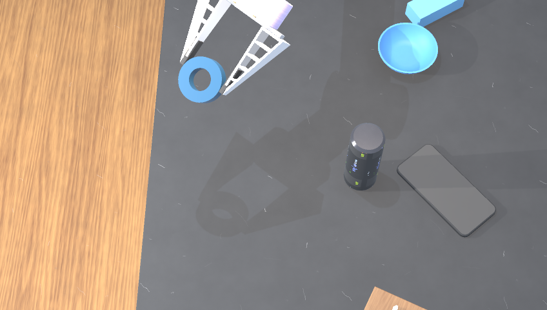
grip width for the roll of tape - 0.06 meters
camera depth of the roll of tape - 1.6 meters
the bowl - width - 0.1 meters
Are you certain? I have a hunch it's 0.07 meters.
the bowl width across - 0.1 meters
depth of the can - 1.76 meters
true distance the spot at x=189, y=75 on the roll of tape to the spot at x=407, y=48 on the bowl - 0.52 meters
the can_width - 0.05 meters
